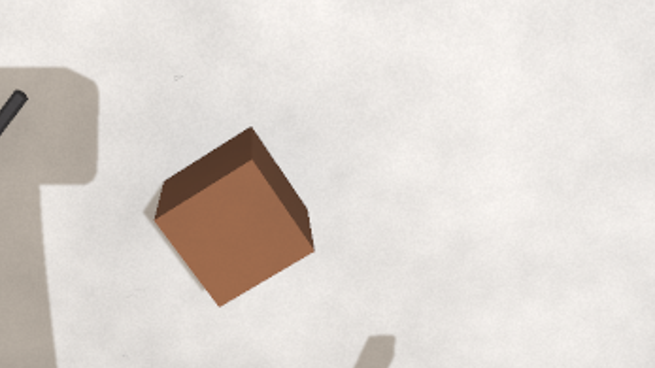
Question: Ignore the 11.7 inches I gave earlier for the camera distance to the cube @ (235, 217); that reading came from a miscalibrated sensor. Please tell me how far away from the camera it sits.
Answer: Close to 9.1 inches.

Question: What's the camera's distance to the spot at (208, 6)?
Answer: 9.5 inches from the camera.

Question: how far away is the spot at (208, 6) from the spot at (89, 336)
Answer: My estimate is 4.3 inches.

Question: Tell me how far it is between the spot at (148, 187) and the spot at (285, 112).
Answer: The distance is about 1.8 inches.

